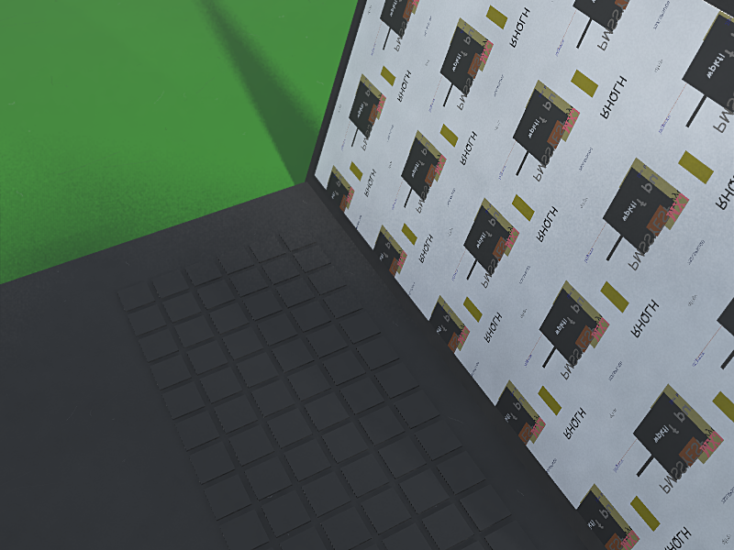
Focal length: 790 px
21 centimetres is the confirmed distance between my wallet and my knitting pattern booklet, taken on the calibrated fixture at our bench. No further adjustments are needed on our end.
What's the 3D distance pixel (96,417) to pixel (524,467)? 19.8 centimetres
